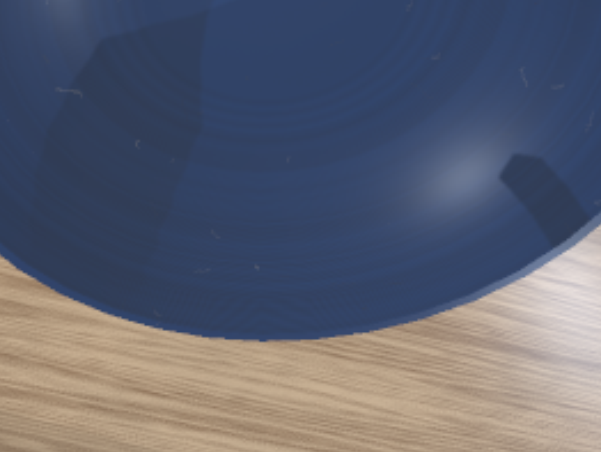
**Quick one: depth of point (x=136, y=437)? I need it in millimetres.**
Around 356 mm

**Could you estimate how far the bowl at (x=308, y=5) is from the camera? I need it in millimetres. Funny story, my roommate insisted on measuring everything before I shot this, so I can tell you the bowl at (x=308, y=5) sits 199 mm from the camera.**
199 mm

